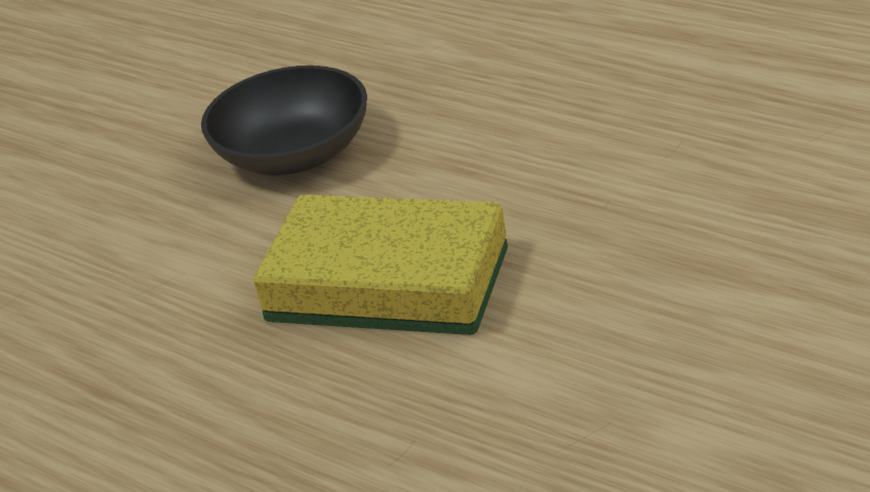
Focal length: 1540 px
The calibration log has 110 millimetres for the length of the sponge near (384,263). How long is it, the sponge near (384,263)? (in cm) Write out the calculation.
Real size ≈ 11.0 cm (your figure)
So the length is 11.0 cm.
